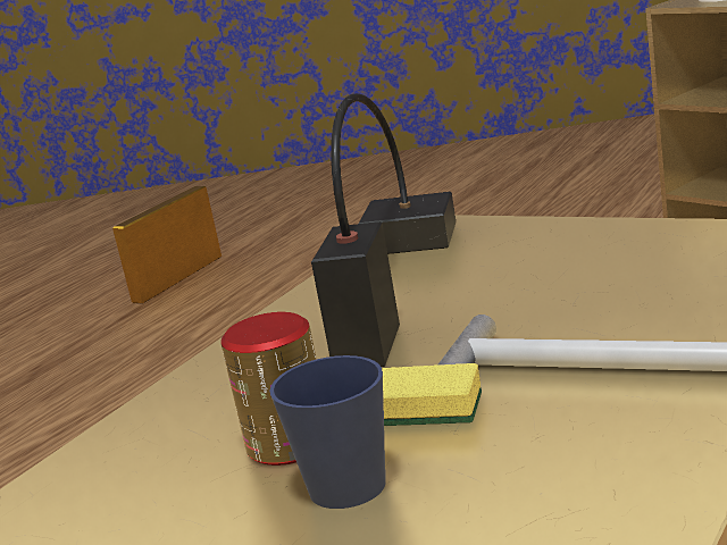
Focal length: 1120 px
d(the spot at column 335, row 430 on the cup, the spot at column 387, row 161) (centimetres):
348.3
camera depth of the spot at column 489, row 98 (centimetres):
427.9
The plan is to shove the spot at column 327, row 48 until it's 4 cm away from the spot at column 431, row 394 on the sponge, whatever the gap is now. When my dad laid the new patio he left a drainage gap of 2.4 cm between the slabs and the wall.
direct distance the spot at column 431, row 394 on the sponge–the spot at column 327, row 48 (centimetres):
346.6
